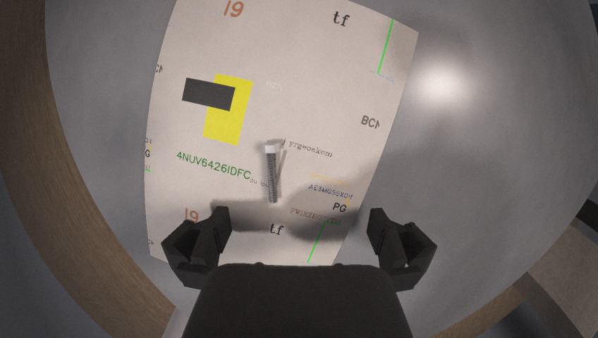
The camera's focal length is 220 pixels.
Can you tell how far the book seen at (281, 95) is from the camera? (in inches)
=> 4.9 inches
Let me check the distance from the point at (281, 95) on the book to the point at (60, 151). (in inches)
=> 79.8 inches
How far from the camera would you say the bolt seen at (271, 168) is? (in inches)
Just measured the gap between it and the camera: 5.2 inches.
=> 5.2 inches
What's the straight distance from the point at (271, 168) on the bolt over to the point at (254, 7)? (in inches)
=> 4.1 inches
